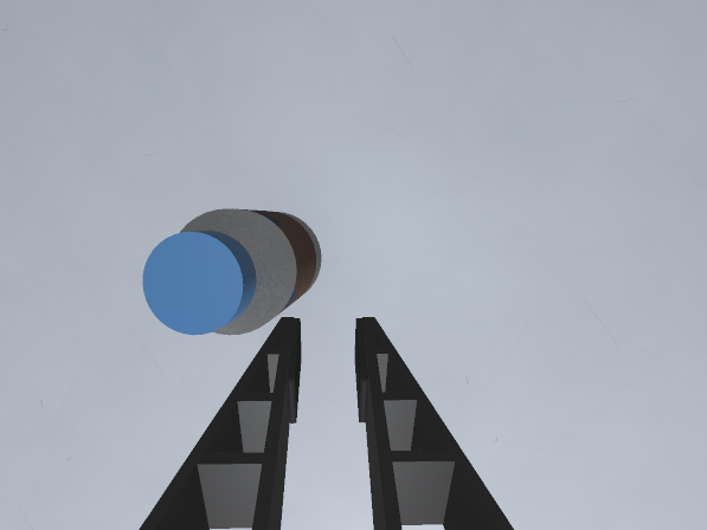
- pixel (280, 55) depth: 22.6 cm
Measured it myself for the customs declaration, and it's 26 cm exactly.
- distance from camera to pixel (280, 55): 26 cm
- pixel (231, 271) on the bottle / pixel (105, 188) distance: 16.1 cm
